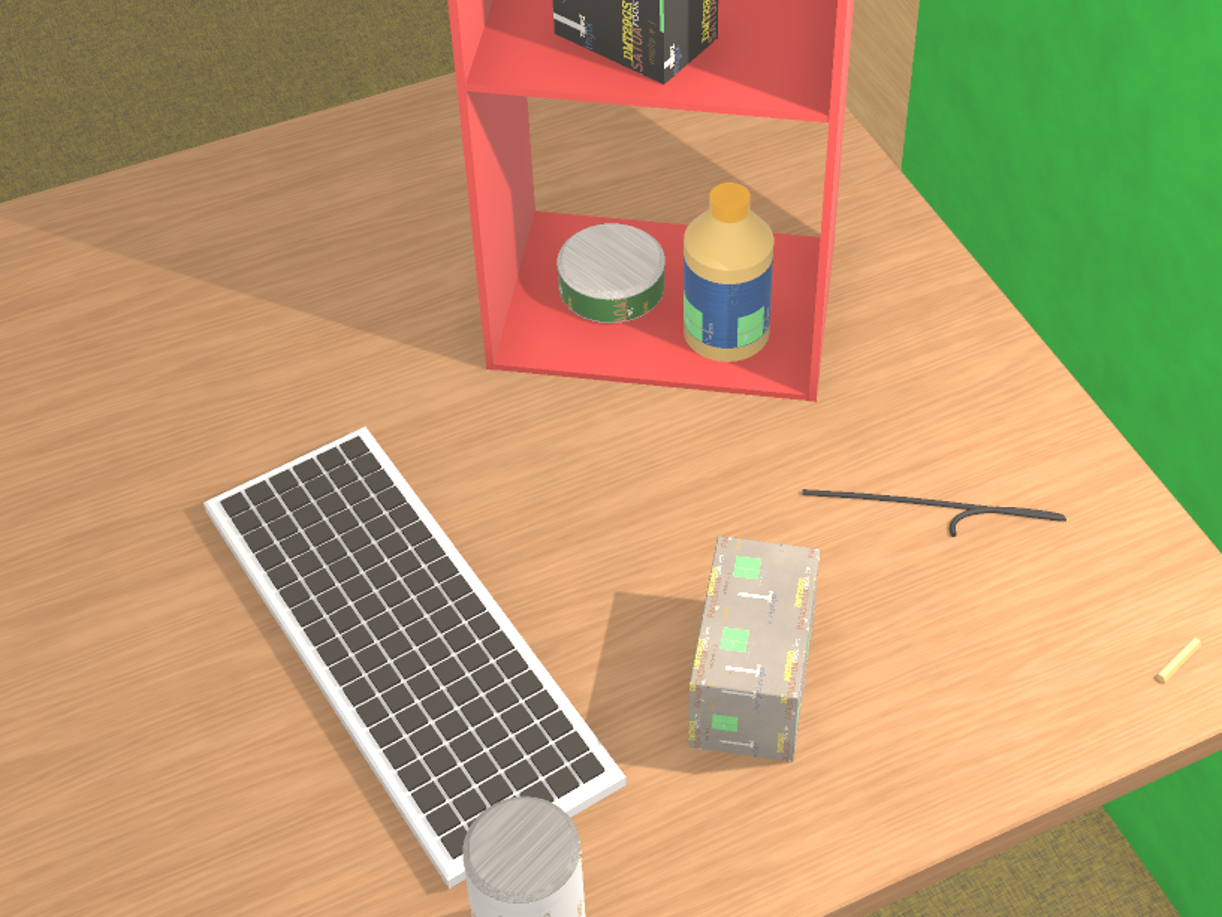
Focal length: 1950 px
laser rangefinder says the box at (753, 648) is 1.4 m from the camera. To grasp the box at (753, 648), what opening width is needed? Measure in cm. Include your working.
Distance ≈ 140.0 cm (as stated)
Opposite edges: (698, 640), (807, 655)
Span in the image = √((807 - 698)² + (655 - 640)²) = 110 px
Actual span = distance · span in the image / focal length = 140.0 · 110 / 1950 = 7.9 cm
